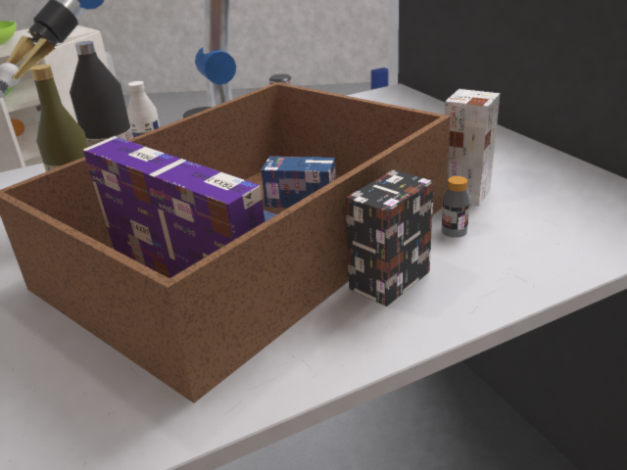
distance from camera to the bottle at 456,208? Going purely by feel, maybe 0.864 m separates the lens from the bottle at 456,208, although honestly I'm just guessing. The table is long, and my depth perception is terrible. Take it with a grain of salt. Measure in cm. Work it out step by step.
Real size ≈ 10.2 cm
Endpoints: (453, 237), (458, 176)
Size in the image = √((458 − 453)² + (237 − 176)²) = 61 px
Focal length ≈ 610 px
Distance from the camera = focal length × real size ÷ size in the image = 610 × 10.2 ÷ 61 = 102.0 cm
